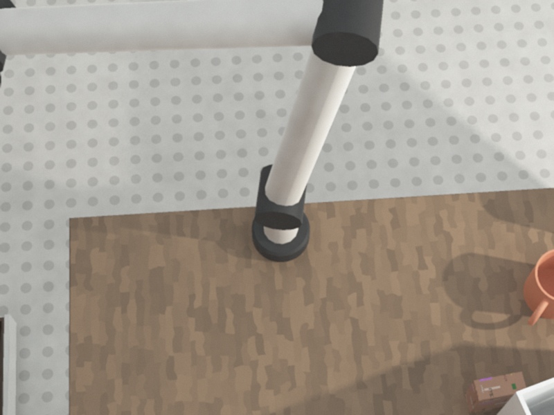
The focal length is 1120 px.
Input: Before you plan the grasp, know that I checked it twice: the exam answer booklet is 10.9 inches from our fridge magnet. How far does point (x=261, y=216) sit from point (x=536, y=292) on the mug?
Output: 16.8 inches
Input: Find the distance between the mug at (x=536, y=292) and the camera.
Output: 65.4 inches
